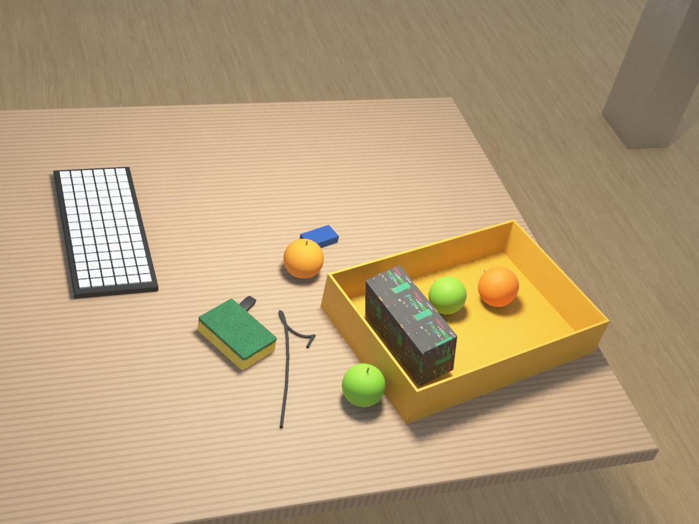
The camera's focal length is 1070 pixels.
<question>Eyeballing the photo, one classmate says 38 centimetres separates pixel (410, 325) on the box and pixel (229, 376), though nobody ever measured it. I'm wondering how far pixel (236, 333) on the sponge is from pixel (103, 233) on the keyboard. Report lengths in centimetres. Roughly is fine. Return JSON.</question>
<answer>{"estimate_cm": 31}</answer>
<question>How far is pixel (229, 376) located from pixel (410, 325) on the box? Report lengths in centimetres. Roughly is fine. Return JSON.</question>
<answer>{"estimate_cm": 28}</answer>
